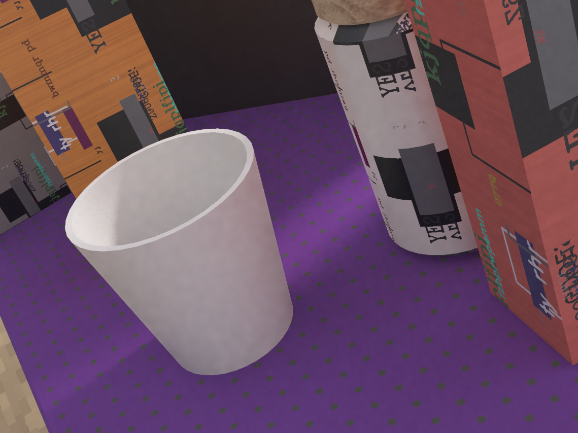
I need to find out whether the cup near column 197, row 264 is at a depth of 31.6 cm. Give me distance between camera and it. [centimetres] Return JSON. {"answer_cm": 34}
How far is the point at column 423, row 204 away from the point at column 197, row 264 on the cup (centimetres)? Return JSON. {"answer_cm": 10.3}
